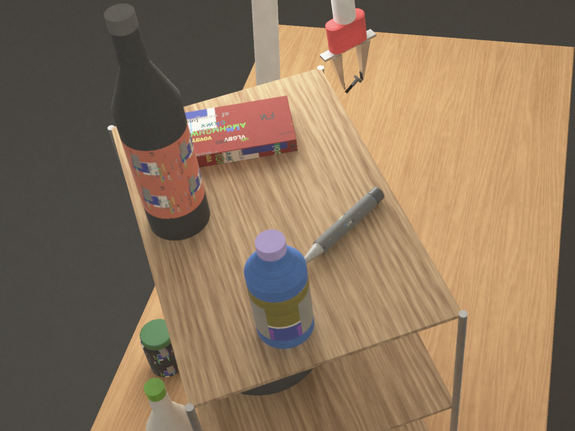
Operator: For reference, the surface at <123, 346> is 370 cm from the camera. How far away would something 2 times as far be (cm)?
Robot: Going by the figure you gave, it's 740 cm.
